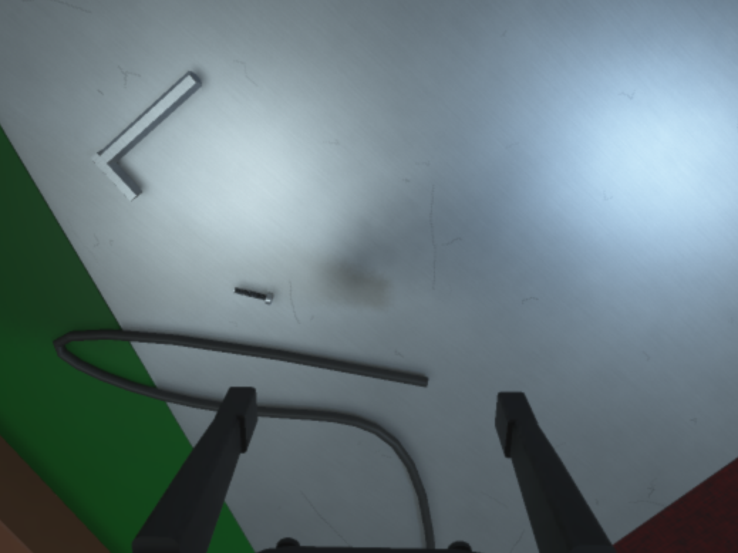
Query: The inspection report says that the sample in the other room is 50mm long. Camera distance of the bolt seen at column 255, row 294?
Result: 254mm
